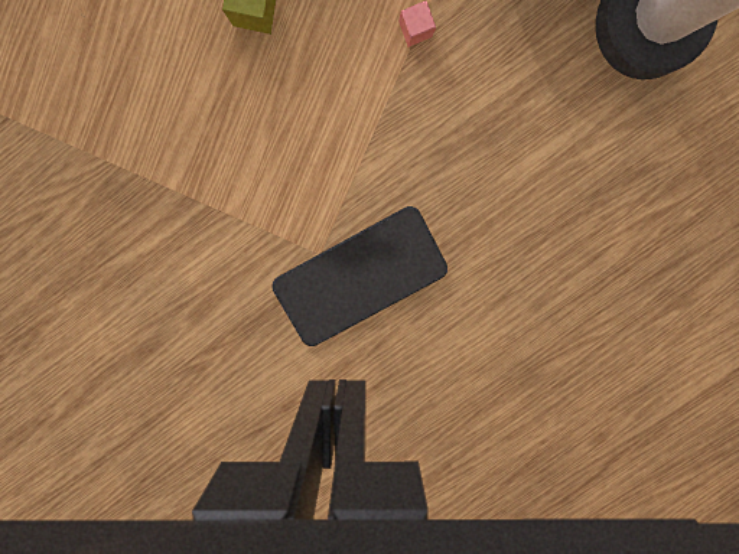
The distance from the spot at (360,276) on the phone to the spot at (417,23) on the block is 20.4 cm.
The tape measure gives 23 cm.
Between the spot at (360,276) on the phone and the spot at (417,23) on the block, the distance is 23 cm.
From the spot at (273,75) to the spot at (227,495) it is 40.2 cm.
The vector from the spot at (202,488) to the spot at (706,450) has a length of 54.1 cm.
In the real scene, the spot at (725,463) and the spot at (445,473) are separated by 30.6 cm, point to point.
